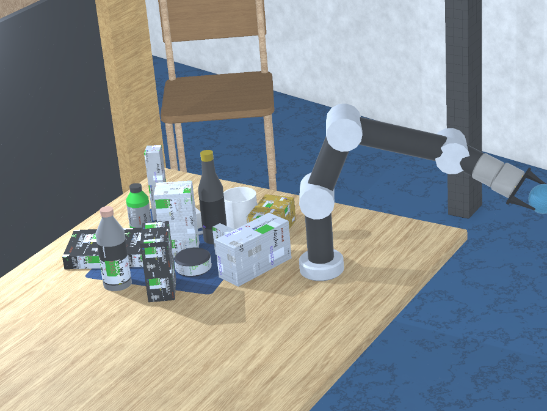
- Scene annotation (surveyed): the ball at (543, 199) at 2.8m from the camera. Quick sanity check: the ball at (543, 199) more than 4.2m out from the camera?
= no
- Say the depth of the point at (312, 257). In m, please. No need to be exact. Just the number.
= 2.9
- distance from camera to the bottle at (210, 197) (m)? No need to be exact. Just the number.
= 3
